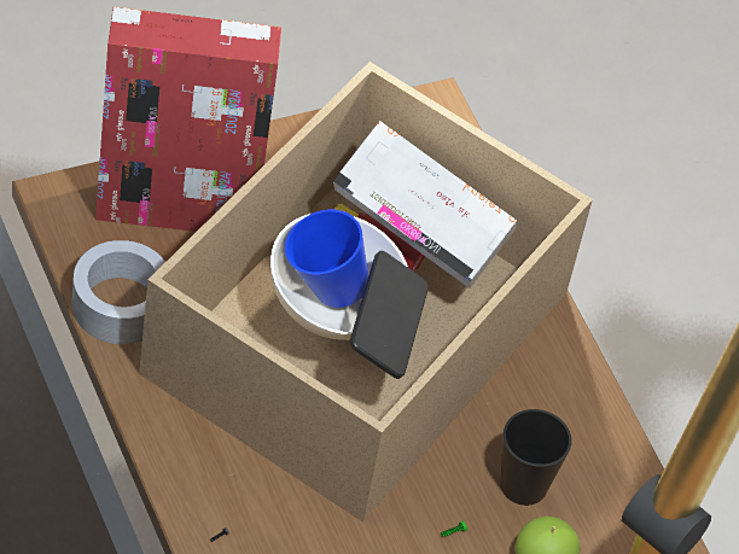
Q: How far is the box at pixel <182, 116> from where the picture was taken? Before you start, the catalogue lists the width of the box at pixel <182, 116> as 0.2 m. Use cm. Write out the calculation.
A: Physical span ≈ 20.0 cm (from the question)
Opposite edges: (102, 113), (267, 133)
Span in pixels = √((267 - 102)² + (133 - 113)²) = 166 px
Focal length ≈ 3030 px
Depth = focal length × physical span / span in pixels = 3030 × 20.0 / 166 = 365.1 cm
